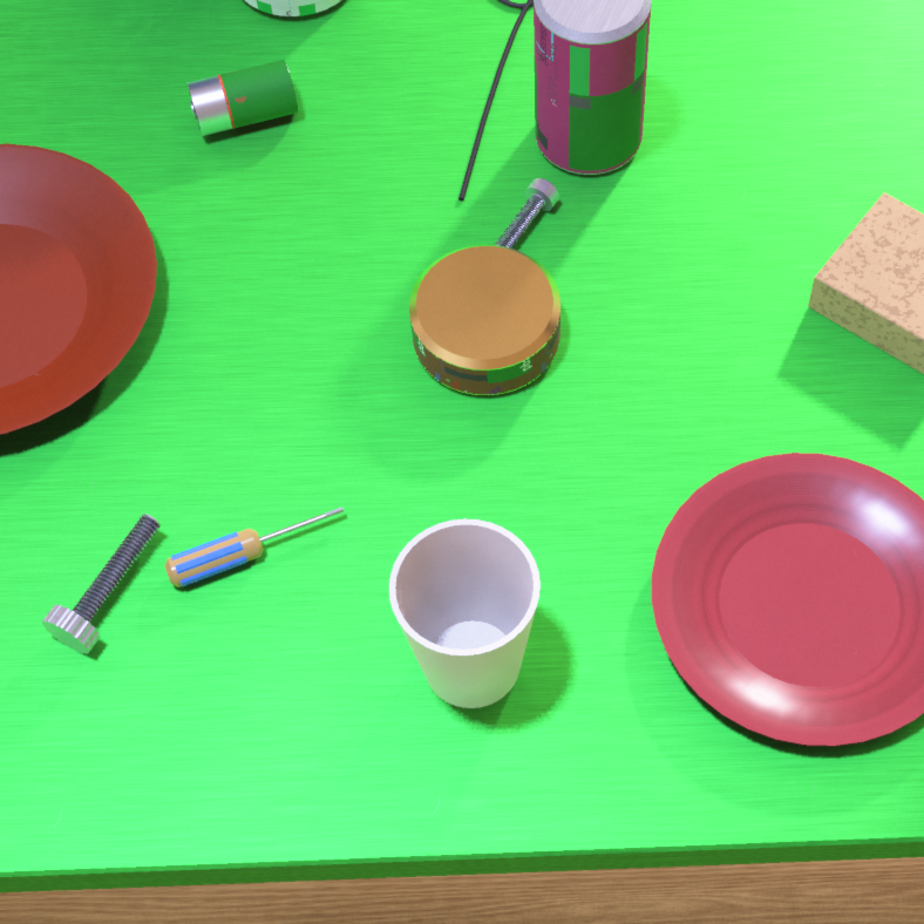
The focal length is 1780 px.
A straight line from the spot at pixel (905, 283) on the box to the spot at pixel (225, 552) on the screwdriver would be 41cm long.
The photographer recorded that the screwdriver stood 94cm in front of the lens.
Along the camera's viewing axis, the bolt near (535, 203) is 106cm out.
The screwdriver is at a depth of 94cm.
